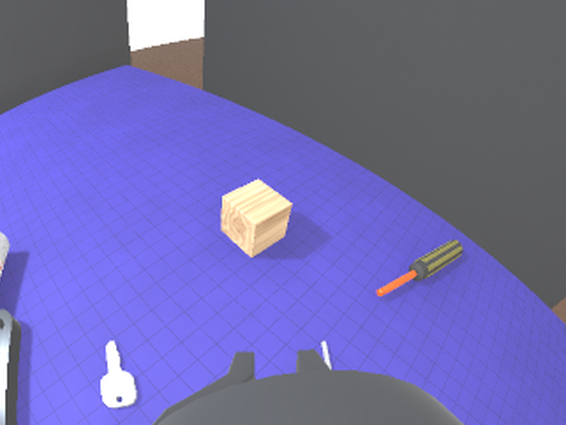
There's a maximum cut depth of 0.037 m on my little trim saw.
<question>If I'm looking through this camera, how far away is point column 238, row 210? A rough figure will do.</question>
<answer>0.2 m</answer>
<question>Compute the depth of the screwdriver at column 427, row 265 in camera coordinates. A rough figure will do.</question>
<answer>0.22 m</answer>
